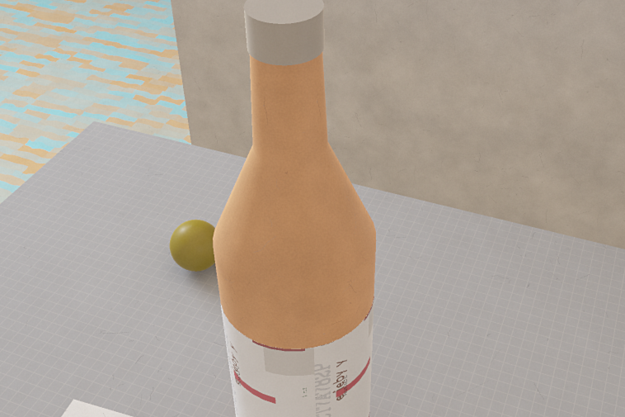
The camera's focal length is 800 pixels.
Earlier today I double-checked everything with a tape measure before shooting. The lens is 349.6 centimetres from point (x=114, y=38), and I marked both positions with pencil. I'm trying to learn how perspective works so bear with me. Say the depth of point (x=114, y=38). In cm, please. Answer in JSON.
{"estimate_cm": 349.6}
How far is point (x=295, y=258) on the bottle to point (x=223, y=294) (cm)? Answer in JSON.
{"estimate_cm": 7.1}
